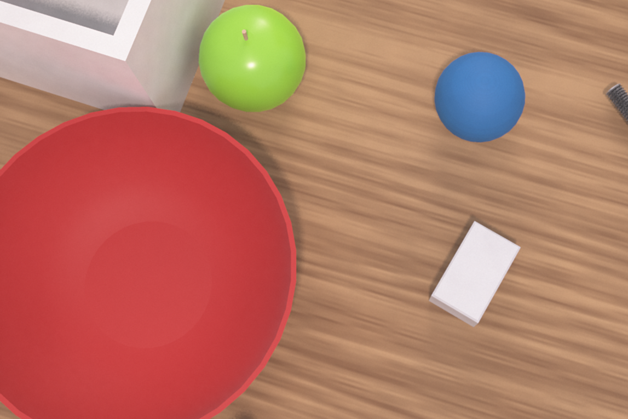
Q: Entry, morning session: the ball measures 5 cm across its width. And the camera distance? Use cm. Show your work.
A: True size = 5.0 cm (as stated)
Opposite edges: (435, 97), (524, 97)
Size in pixels = 524 - 435 = 89 px
Focal length ≈ 910 px
Depth = focal length × true size / size in pixels = 910 × 5.0 / 89 = 51.1 cm
